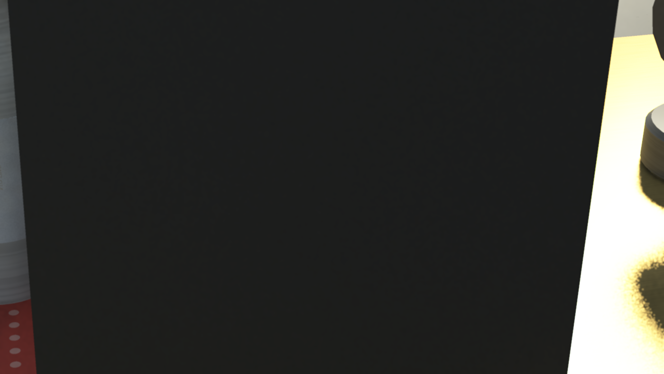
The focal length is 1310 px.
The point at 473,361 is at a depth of 668 millimetres.
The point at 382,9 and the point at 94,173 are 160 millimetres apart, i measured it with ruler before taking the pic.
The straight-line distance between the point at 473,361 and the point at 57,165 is 237 millimetres.
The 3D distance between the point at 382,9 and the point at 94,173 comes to 160 millimetres.
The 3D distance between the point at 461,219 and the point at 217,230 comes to 121 millimetres.
